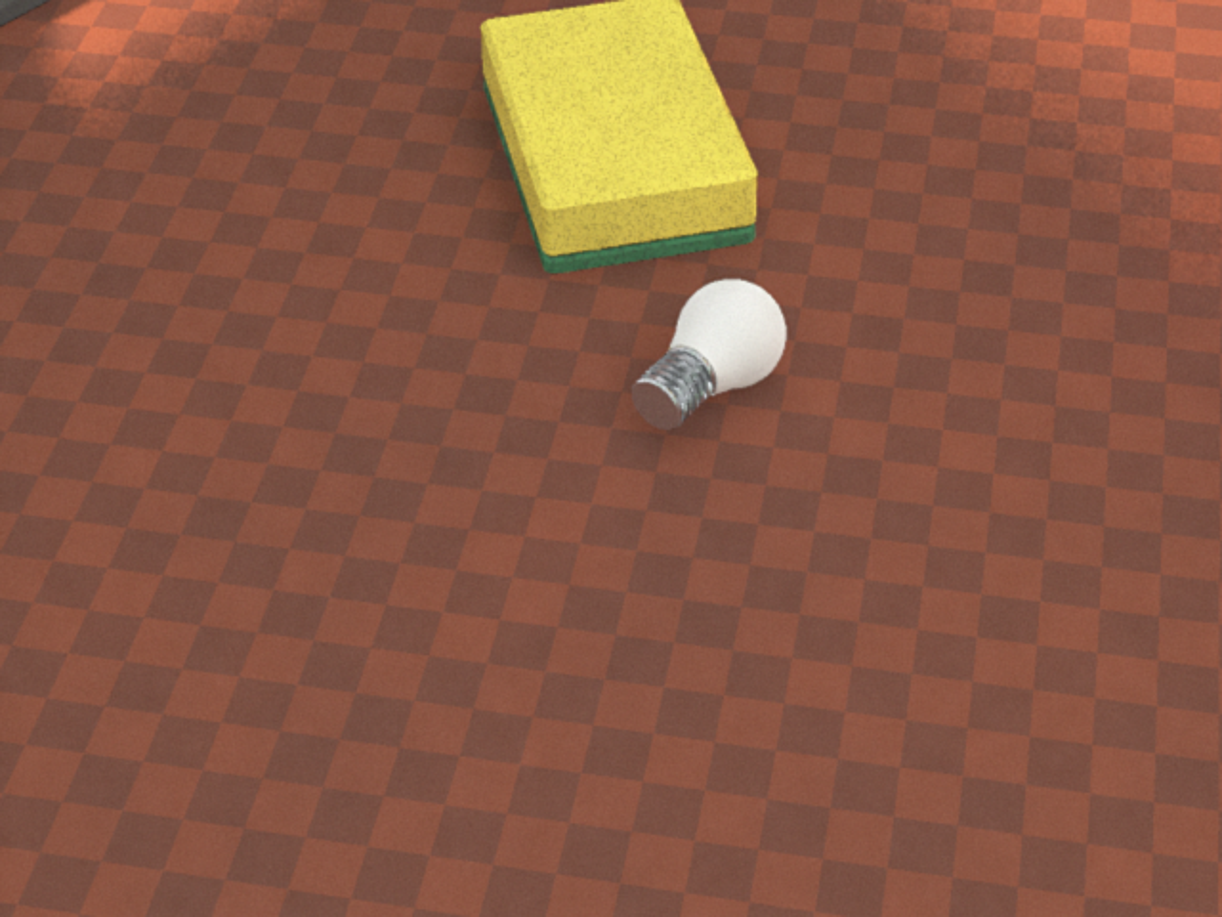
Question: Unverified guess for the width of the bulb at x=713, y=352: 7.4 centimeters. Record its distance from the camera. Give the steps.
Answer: True size ≈ 2.5 cm
Endpoints: (674, 335), (749, 385)
Apparent size = √((749 - 674)² + (385 - 335)²) = 90 px
Focal length ≈ 2370 px
Depth = focal length × true size / apparent size = 2370 × 2.5 / 90 = 65.8 cm
